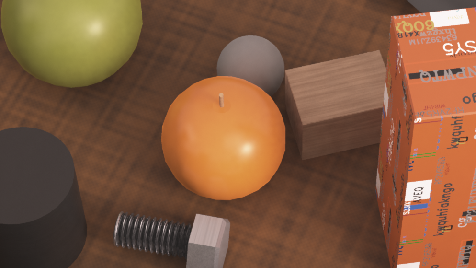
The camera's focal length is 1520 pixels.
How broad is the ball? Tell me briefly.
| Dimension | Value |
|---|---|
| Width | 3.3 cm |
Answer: 3.3 cm wide.
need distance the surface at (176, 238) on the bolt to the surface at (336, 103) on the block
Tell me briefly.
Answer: 10.2 cm
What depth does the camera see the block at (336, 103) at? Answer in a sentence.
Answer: That's 74.5 cm.
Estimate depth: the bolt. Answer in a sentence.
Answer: That's 71.6 cm.
